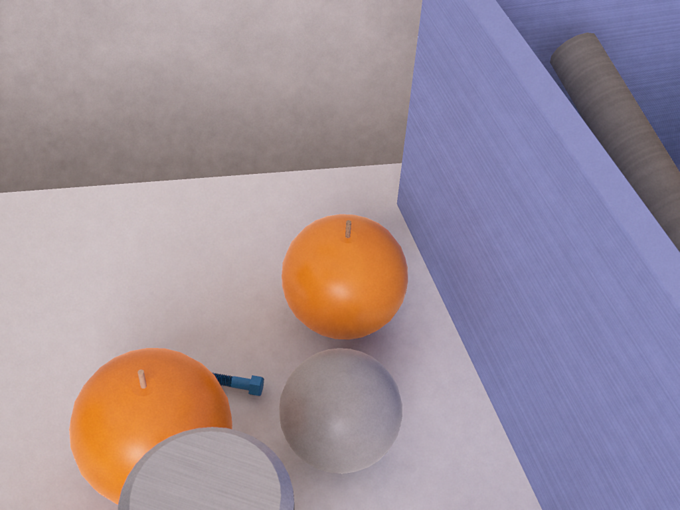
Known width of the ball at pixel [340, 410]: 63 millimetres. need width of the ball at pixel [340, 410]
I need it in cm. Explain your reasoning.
Physical span ≈ 6.3 cm, as given
Answer: 6.3 cm
